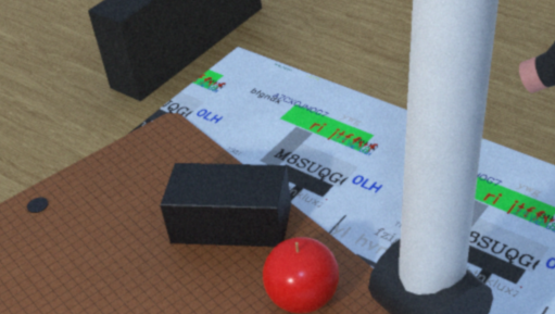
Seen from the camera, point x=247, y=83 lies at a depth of 108 centimetres.
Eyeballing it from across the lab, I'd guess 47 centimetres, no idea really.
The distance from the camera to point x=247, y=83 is 108 centimetres.
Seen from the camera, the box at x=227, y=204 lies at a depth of 84.6 centimetres.
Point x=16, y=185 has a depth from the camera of 225.7 centimetres.
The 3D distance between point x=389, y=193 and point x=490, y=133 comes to 136.6 centimetres.
